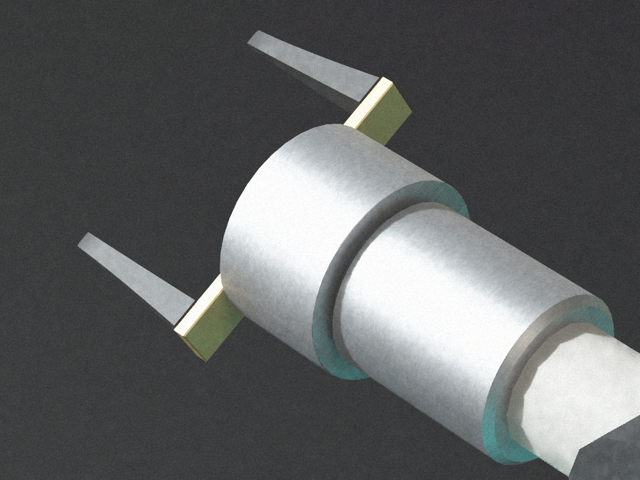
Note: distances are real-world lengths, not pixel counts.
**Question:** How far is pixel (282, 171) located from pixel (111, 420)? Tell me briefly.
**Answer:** About 129.5cm apart.

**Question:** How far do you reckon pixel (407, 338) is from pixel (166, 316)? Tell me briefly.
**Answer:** Approximately 10.8cm.

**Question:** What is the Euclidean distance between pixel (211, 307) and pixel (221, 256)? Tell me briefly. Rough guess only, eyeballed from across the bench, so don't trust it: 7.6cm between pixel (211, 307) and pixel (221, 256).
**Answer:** Around 2.2cm.

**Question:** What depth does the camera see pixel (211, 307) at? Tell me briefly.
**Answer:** About 103.5cm from the camera.

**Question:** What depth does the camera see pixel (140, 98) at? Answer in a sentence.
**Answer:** That's 267.3cm.

